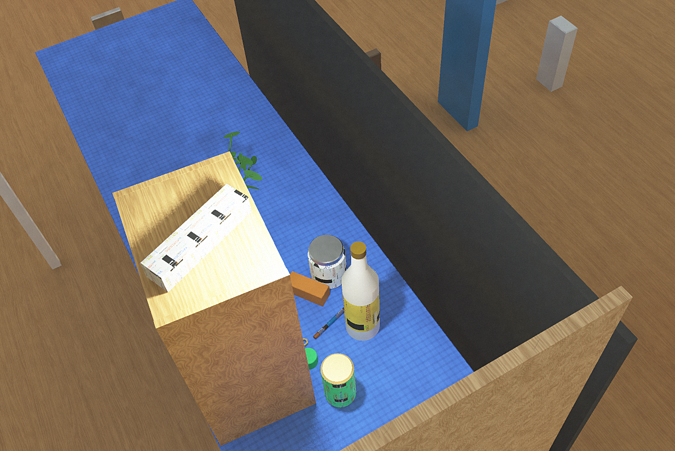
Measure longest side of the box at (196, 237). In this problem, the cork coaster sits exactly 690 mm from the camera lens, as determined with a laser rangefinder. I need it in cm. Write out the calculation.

Distance from the camera: about 105.8 cm
Endpoints: (151, 279), (242, 193)
Span in the image = sqrt((242 - 151)^2 + (279 - 193)^2) = 125 px
Focal length: about 690 px
True span = distance from the camera * span in the image / focal length = 105.8 * 125 / 690 = 19.2 cm
